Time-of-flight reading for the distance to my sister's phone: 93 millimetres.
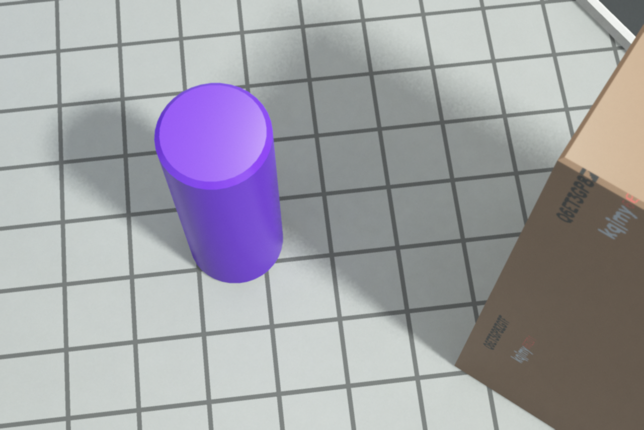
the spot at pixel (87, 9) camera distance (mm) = 363
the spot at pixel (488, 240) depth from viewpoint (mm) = 332
